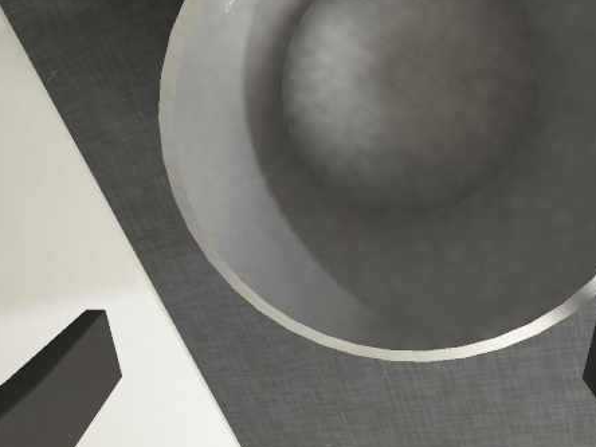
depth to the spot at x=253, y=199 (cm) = 11.6
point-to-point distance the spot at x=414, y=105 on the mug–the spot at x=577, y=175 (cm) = 6.1
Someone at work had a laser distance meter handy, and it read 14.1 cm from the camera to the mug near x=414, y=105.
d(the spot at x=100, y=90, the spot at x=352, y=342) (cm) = 14.1
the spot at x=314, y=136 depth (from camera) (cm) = 15.4
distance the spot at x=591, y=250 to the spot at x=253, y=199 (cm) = 7.9
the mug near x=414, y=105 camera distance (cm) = 14.1
